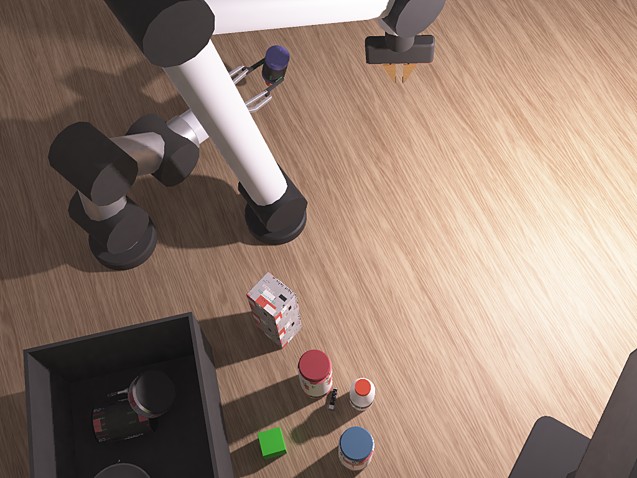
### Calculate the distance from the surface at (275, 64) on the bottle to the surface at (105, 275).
0.59 m

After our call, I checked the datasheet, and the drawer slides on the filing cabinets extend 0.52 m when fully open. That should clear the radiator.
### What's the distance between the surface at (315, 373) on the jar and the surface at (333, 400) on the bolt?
0.13 m

